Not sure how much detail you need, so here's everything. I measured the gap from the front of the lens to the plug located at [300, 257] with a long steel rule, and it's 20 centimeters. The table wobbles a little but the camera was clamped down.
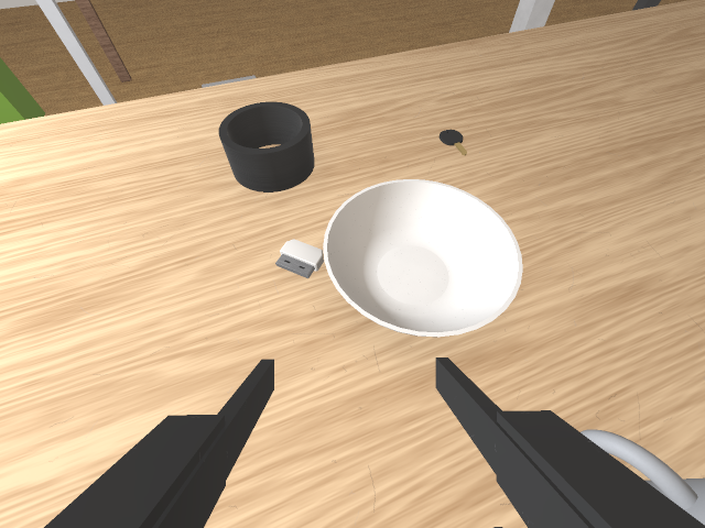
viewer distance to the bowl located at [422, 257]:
21 centimeters.
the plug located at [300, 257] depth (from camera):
20 centimeters.
